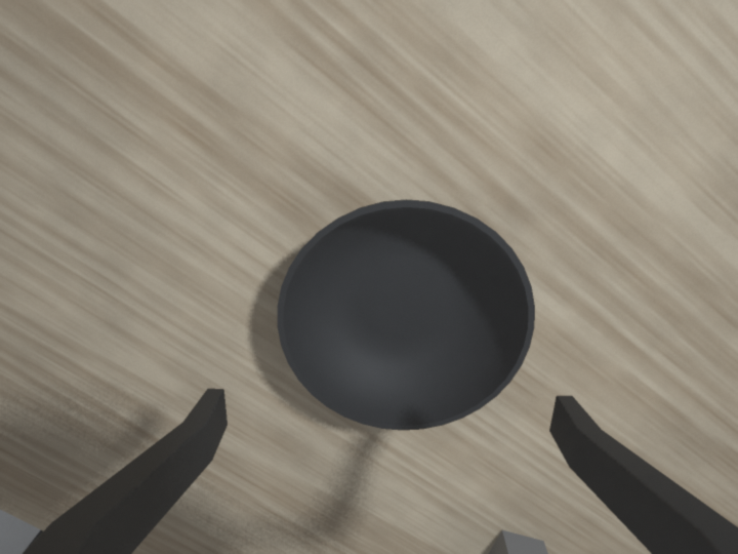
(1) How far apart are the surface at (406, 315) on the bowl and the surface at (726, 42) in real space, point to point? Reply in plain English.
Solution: Going straight from the surface at (406, 315) on the bowl to the surface at (726, 42) covers 18.7 cm.
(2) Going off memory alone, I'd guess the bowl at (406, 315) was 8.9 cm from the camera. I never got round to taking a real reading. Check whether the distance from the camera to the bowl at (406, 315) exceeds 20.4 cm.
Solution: Yes
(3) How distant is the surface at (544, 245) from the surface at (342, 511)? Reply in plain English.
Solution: Measured in 3D, the distance from the surface at (342, 511) to the surface at (544, 245) is 21.3 cm.
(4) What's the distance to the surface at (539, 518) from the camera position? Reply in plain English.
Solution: The surface at (539, 518) has a depth from the camera of 31 cm.
